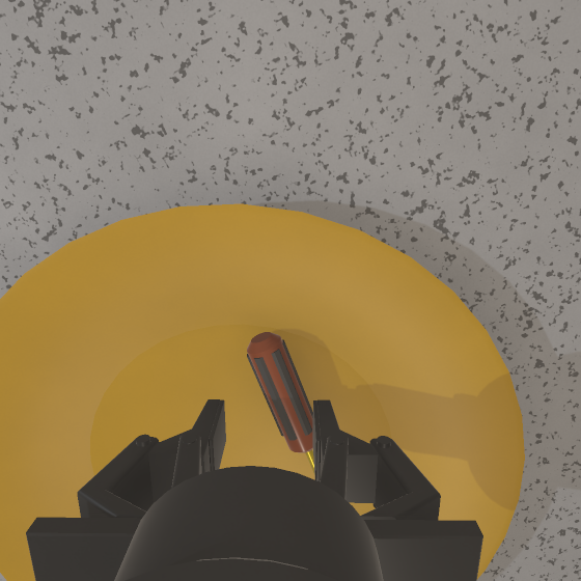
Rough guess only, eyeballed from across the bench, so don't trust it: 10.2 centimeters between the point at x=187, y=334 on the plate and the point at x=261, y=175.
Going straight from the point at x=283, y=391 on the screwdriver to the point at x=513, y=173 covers 12.2 centimeters.
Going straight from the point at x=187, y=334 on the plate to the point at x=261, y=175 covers 7.2 centimeters.
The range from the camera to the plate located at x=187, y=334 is 18.7 centimeters.
